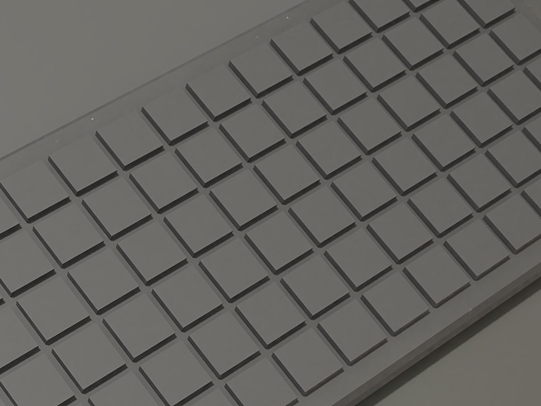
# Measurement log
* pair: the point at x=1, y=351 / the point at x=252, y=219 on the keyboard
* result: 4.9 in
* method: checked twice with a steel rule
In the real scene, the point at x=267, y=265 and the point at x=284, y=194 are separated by 1.4 in, point to point.
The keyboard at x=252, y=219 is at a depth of 25.7 in.
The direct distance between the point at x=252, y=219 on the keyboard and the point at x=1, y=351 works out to 4.9 in.
